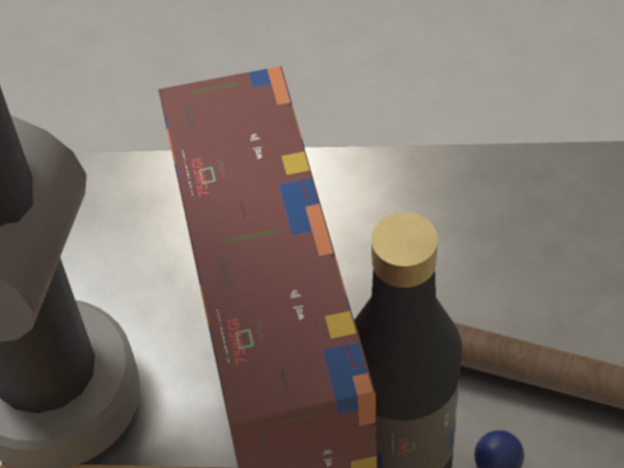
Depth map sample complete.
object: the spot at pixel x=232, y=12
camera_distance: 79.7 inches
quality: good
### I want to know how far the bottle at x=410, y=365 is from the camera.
It's 25.5 inches away.

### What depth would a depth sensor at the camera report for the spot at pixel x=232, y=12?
The stated value is 79.7 inches.

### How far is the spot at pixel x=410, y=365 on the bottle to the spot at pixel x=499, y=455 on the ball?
Straight line: 5.5 inches.

